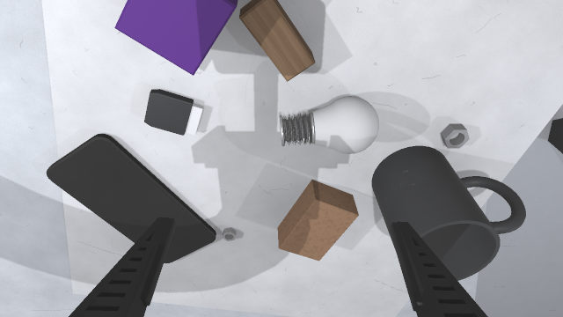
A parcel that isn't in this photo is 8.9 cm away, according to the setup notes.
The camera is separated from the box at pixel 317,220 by 34.1 cm.
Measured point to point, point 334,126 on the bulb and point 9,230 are 34.5 cm apart.
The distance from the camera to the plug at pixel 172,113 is 29.3 cm.
